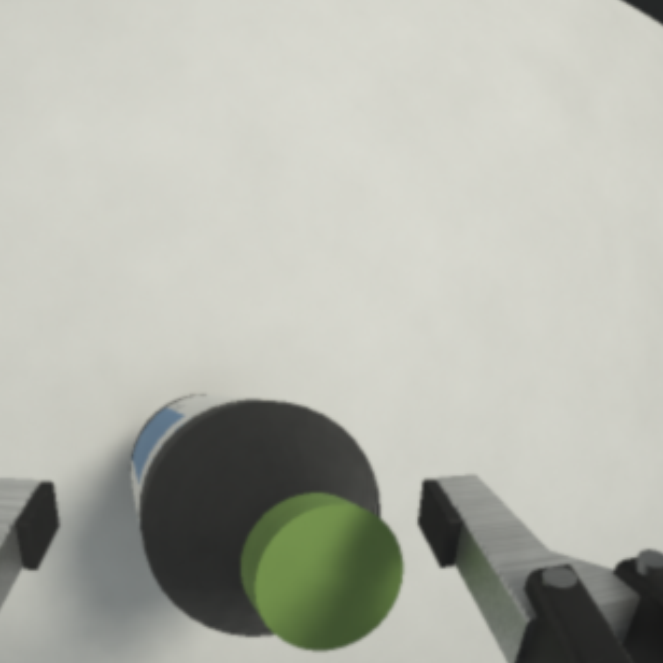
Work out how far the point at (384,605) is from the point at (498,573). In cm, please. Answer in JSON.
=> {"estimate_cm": 4.5}
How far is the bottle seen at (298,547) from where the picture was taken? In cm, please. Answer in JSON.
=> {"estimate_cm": 10.8}
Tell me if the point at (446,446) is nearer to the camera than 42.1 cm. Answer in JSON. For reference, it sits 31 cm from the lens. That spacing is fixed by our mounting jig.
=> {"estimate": true}
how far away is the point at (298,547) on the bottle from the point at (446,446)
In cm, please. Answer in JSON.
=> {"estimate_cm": 21.3}
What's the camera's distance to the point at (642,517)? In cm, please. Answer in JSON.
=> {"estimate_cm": 35.9}
